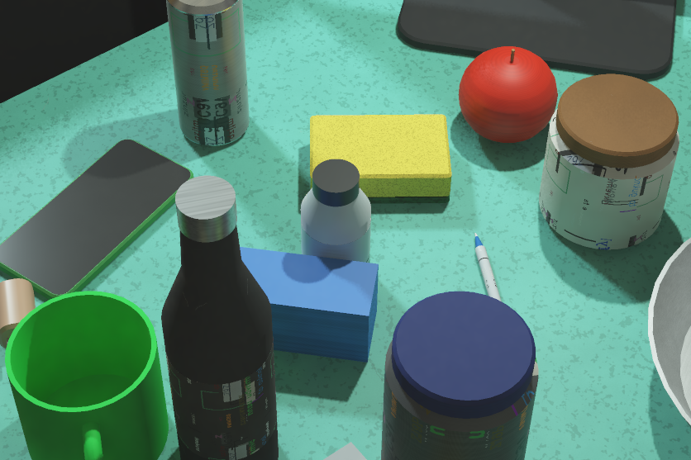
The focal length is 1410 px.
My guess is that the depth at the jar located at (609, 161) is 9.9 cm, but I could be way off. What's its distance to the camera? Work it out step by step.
Physical size: about 8.4 cm
Edges: (546, 149), (671, 174)
Size in the image = sqrt((671 - 546)^2 + (174 - 149)^2) = 127 px
Distance = focal length * physical size / size in the image = 1410 * 8.4 / 127 = 93.3 cm
